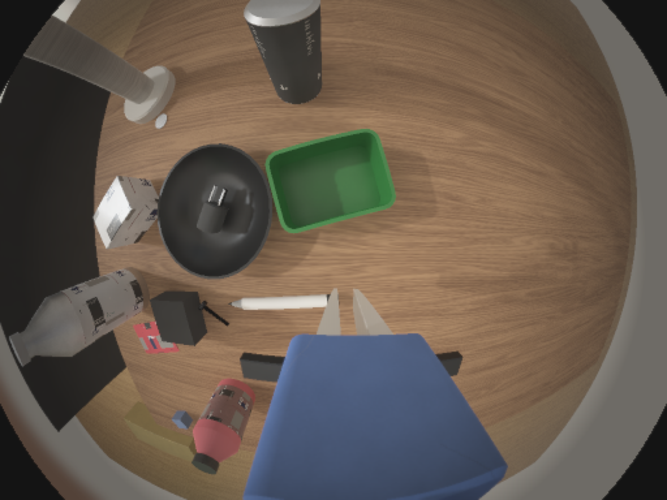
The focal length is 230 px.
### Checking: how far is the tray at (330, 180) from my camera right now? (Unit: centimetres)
Around 23.1 centimetres.

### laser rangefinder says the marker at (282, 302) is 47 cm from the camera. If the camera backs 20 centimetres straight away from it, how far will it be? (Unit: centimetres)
67 centimetres.

